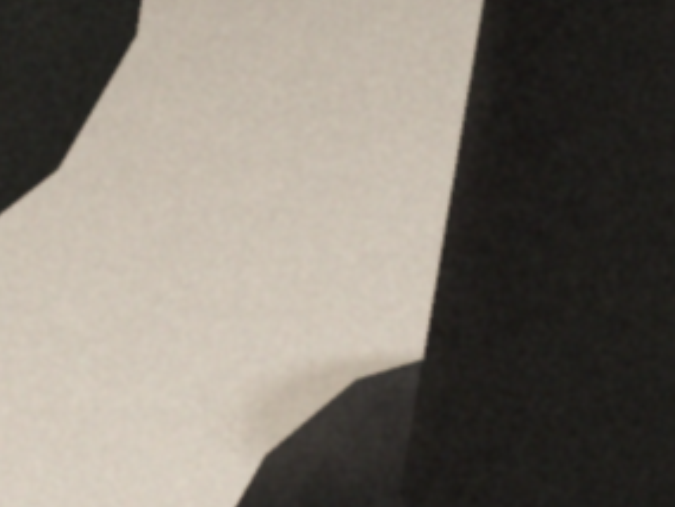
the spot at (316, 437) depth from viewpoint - 0.477 m
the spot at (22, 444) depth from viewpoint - 0.971 m
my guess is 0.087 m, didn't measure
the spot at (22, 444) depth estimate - 0.971 m
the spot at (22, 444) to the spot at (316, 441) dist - 0.505 m
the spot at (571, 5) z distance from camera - 0.415 m
